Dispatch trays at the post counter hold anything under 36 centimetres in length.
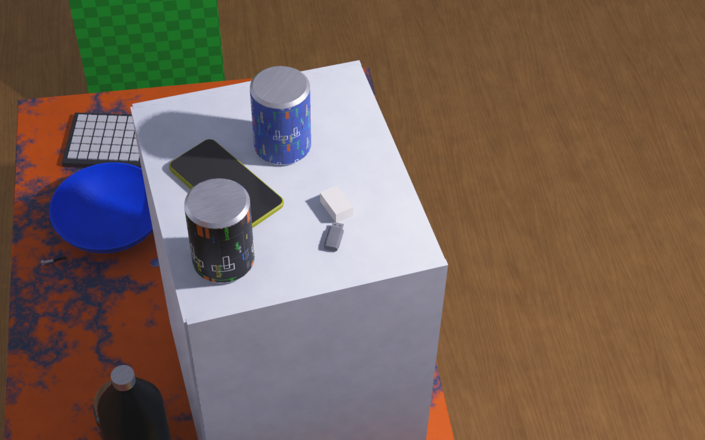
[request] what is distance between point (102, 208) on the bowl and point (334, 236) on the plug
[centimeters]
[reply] about 81 centimetres
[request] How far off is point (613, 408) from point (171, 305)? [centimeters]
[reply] about 141 centimetres
